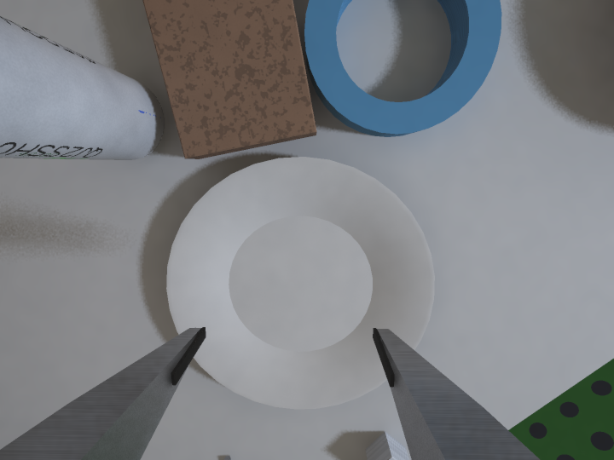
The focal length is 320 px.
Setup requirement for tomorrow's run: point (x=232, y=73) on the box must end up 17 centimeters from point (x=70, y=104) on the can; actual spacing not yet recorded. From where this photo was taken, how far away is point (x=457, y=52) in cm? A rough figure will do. About 20 centimeters.
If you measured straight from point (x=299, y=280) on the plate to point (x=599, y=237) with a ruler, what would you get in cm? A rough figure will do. About 22 centimeters.
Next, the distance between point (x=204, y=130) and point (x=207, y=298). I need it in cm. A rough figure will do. About 12 centimeters.
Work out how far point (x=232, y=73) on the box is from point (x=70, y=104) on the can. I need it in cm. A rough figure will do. About 9 centimeters.
